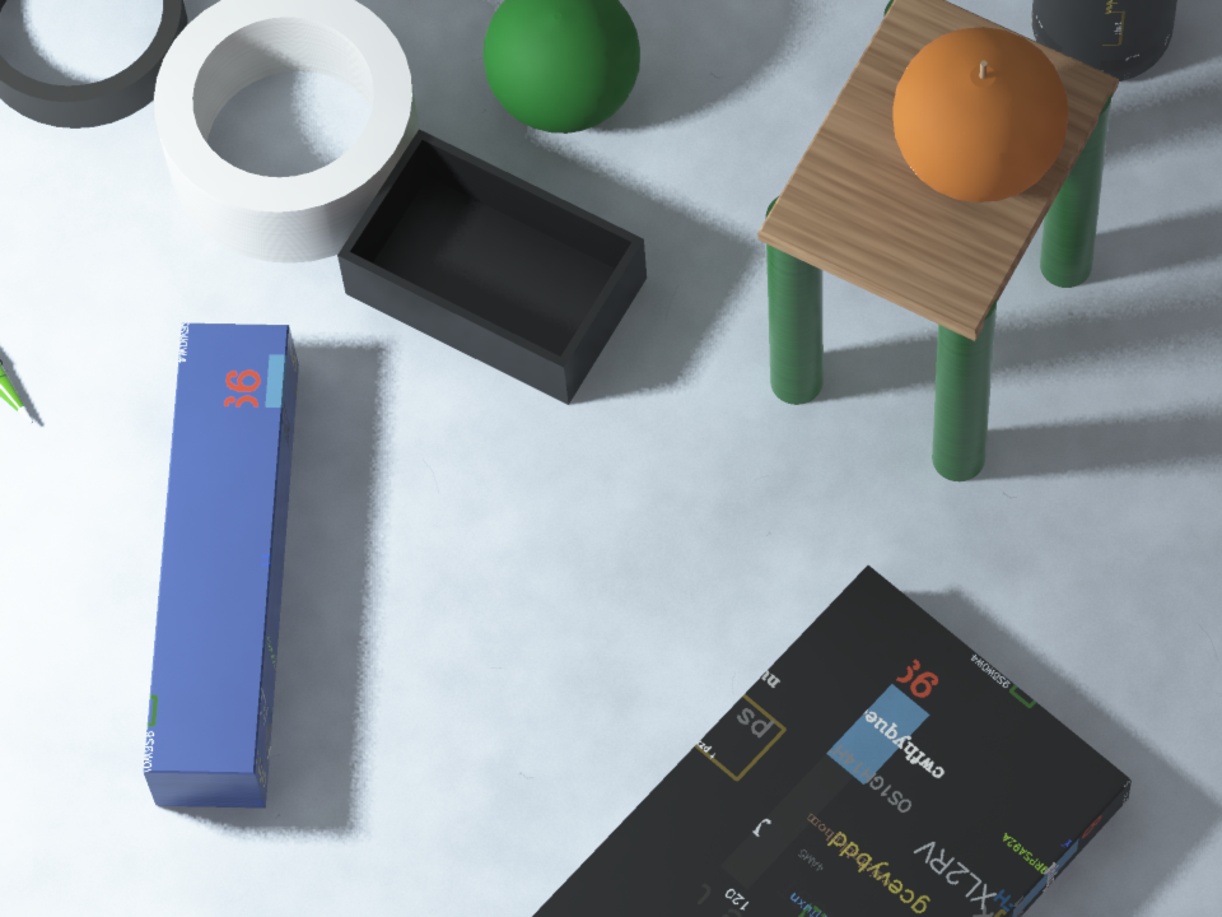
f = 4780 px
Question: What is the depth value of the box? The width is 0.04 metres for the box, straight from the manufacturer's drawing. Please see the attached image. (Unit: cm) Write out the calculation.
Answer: Physical size ≈ 4.0 cm (your figure)
Endpoints: (162, 561), (283, 570)
Apparent size = sqrt((283 - 162)^2 + (570 - 561)^2) = 121 px
Depth = focal length * physical size / apparent size = 4780 * 4.0 / 121 = 158.0 cm
